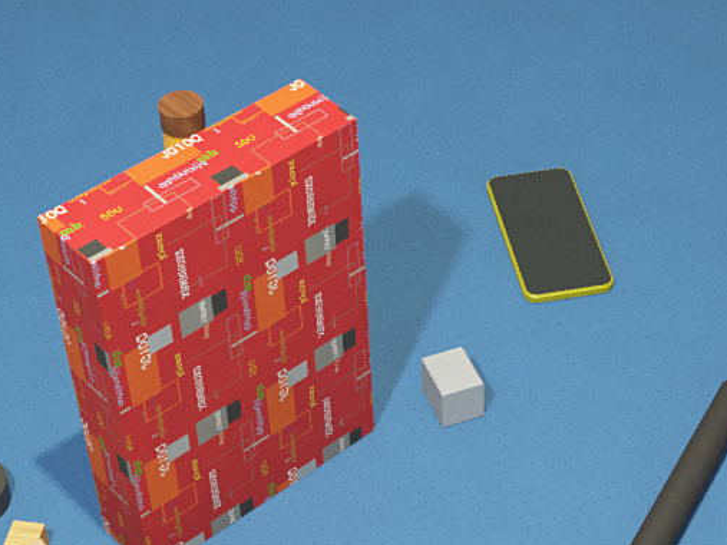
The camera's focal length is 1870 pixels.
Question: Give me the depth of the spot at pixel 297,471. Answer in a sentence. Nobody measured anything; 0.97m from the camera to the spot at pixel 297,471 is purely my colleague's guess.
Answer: That's 1.31m.

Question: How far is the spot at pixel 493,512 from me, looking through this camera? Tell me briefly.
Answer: Roughly 1.28m.

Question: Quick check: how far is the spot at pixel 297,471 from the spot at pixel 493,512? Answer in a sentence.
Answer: I'd say 0.14m.

